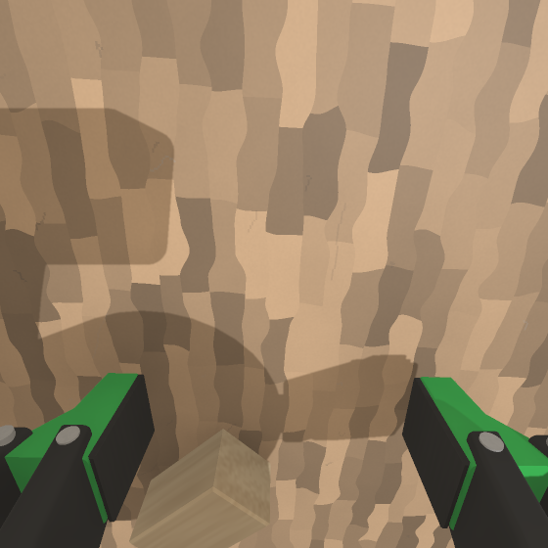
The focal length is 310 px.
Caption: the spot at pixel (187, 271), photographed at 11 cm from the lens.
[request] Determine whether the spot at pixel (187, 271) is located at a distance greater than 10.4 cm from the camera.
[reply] Yes.
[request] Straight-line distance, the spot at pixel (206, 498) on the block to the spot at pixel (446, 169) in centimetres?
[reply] 14 cm.
